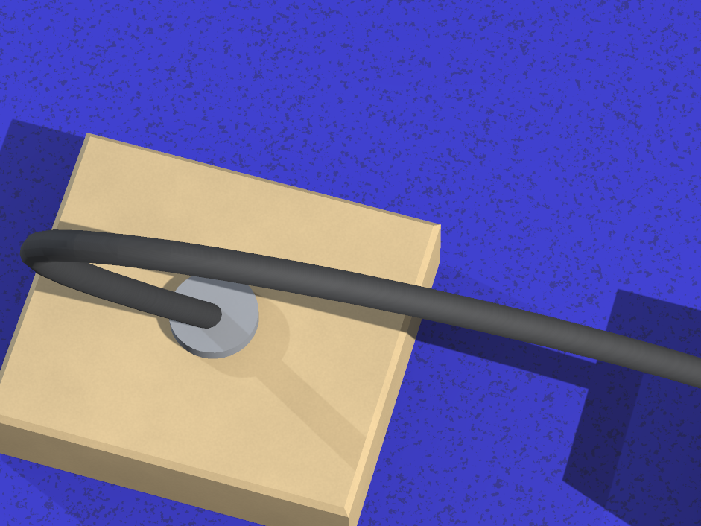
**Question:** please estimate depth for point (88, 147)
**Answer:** 1.25 metres

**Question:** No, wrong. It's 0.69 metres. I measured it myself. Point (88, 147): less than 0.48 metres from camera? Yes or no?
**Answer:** no

